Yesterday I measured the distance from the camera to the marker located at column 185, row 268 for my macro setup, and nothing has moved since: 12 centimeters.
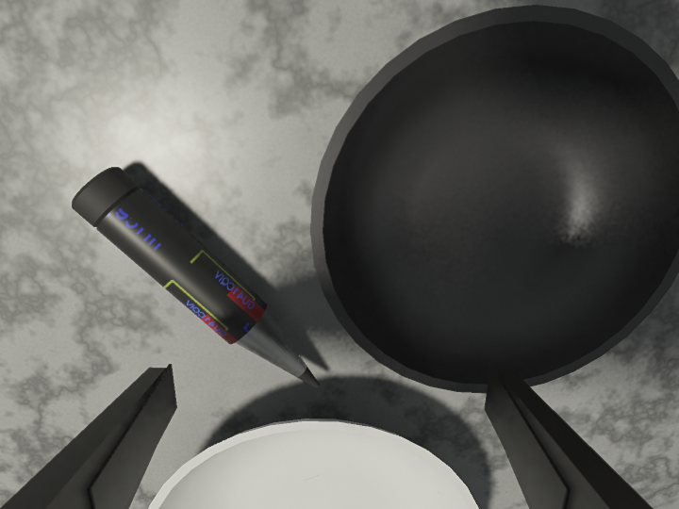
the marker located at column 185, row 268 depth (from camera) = 12 centimeters
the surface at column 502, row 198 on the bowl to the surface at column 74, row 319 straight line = 14.3 centimeters
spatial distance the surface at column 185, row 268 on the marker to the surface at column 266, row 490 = 9.8 centimeters
